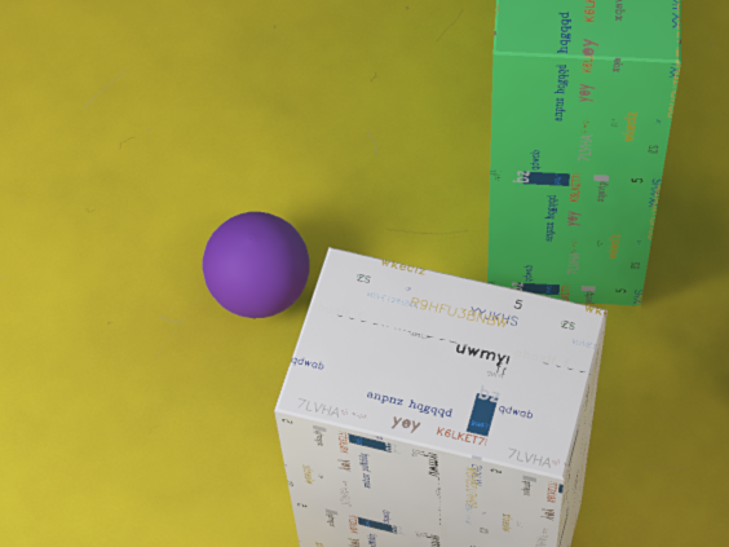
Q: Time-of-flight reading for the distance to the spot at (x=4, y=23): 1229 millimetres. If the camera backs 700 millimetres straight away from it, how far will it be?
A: 1929 millimetres.
